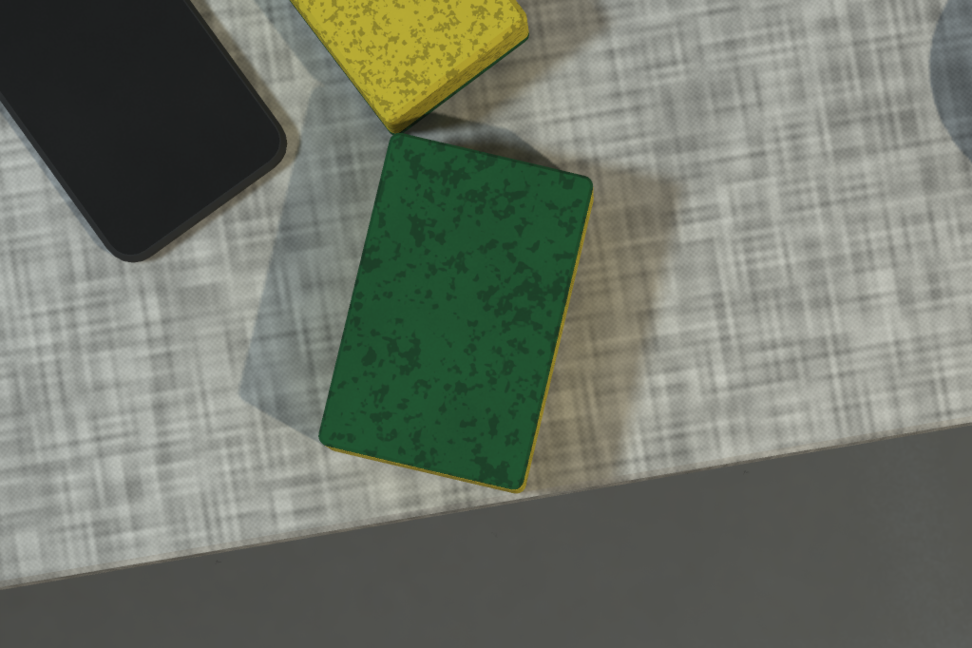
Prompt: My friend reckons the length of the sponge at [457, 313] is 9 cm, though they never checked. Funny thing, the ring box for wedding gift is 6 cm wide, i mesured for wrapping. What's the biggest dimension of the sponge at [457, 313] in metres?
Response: 0.11 m

